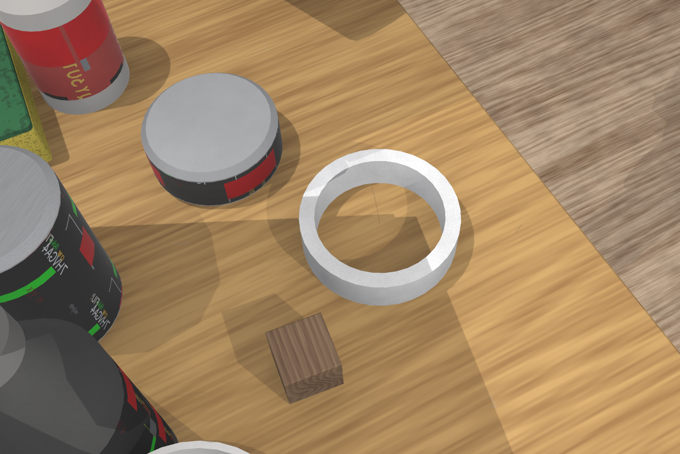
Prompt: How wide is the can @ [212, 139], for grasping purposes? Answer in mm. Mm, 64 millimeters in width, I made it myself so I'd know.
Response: 64 millimeters

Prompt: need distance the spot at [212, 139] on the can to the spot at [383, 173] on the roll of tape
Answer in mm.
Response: It comes to 83 millimeters.

